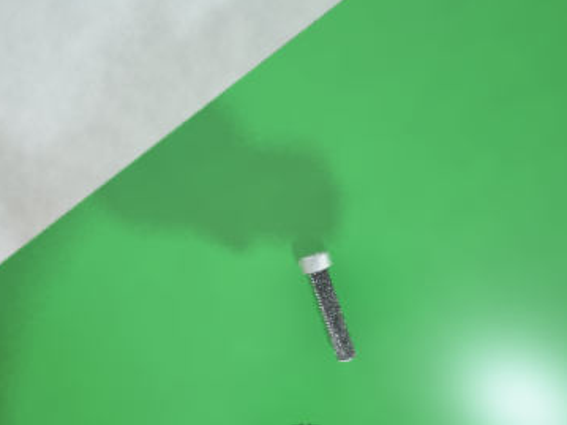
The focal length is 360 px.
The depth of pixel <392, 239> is 208 mm.
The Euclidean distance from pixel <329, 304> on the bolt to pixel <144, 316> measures 130 mm.
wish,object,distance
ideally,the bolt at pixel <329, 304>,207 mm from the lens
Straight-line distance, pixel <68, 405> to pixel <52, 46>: 1383 mm.
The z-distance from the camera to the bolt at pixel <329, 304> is 200 mm.
